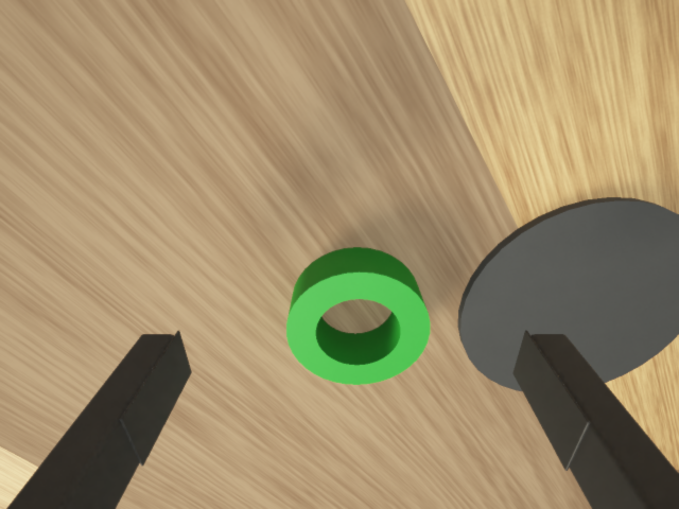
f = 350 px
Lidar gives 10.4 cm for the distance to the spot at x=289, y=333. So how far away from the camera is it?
10.4 cm
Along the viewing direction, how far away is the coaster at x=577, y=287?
about 11.1 cm
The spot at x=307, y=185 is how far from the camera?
about 9.8 cm
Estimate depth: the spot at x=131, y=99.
about 8.8 cm
